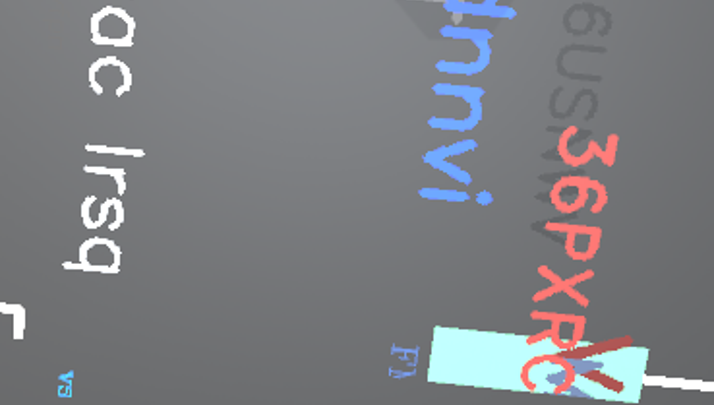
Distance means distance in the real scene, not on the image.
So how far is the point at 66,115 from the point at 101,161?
1.1 cm
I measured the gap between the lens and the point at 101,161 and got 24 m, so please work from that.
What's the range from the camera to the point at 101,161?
That 24 m doesn't fit this picture. I'd estimate 23.5 cm.
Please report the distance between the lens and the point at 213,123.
23.4 cm
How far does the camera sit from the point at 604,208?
24 cm
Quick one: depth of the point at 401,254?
24.1 cm
